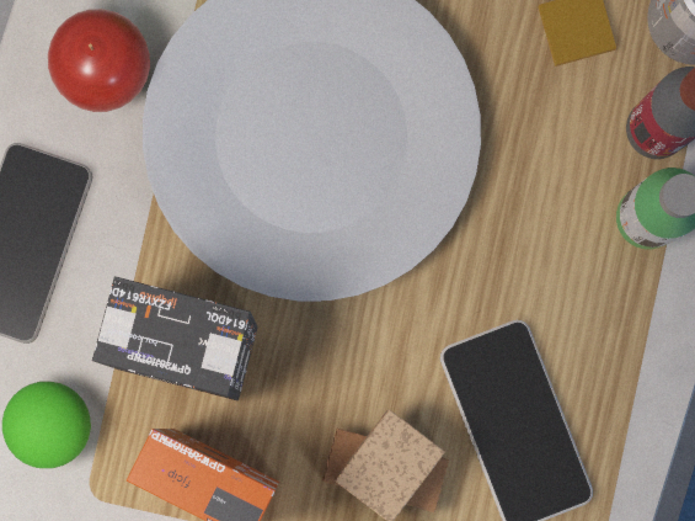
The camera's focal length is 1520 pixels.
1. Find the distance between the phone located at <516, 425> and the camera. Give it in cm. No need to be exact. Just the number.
118
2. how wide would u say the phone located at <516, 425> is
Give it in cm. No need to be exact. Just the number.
7
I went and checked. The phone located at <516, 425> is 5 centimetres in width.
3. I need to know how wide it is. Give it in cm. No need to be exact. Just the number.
5
